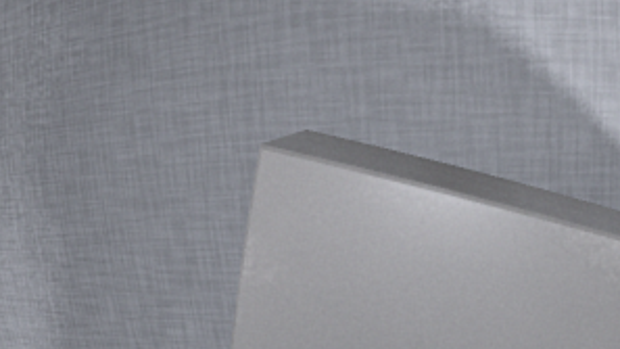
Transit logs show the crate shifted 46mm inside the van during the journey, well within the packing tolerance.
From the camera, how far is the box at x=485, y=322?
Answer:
100mm
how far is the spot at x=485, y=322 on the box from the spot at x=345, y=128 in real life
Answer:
58mm
